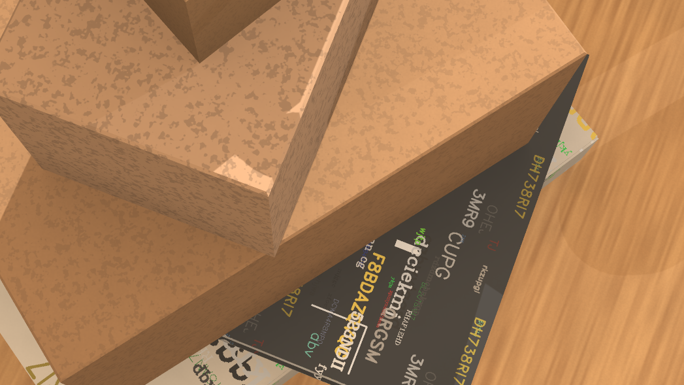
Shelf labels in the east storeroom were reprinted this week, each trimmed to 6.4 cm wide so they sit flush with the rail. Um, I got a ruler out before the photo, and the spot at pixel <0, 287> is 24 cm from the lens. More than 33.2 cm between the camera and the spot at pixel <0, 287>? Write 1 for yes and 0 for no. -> 0
